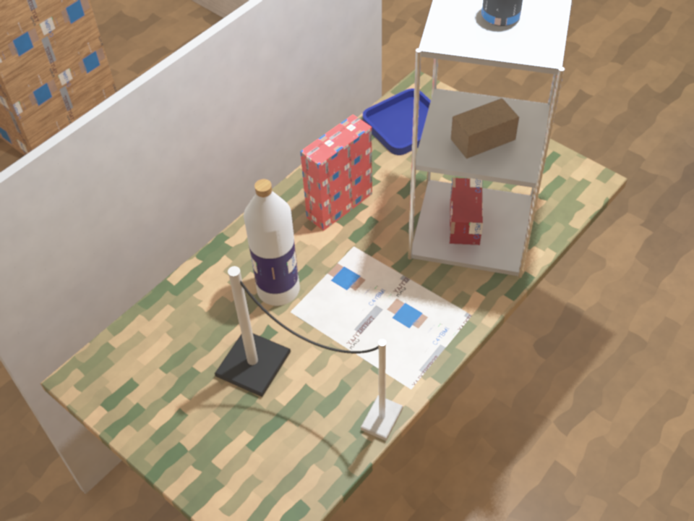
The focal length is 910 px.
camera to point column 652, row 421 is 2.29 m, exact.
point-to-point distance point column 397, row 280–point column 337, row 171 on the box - 0.24 m
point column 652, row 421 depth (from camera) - 2.29 m
